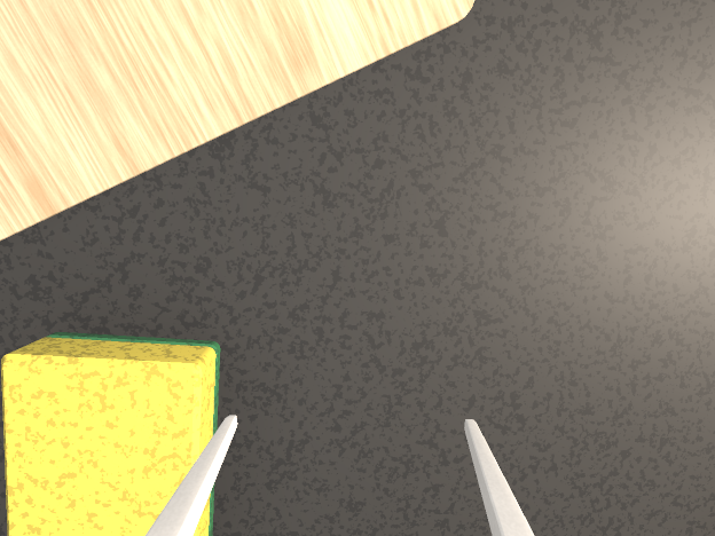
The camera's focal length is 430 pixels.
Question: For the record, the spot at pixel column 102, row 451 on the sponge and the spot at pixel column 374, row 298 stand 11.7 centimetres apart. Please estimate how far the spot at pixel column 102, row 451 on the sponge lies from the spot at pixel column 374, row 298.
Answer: 11.7 centimetres.

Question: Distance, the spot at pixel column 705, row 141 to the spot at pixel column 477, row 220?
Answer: 10.9 centimetres.

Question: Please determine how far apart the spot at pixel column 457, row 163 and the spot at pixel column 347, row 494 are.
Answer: 15.9 centimetres.

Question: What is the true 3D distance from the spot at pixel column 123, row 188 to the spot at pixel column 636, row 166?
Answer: 21.7 centimetres.

